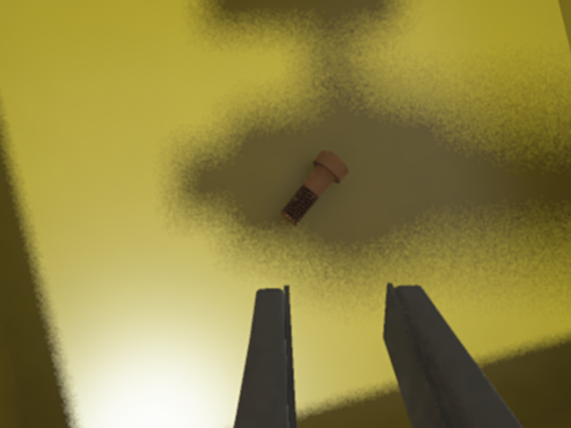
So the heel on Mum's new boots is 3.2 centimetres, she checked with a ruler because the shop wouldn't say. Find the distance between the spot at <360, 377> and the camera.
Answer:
18.2 centimetres.
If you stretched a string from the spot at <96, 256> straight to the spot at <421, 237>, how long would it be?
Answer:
11.8 centimetres.
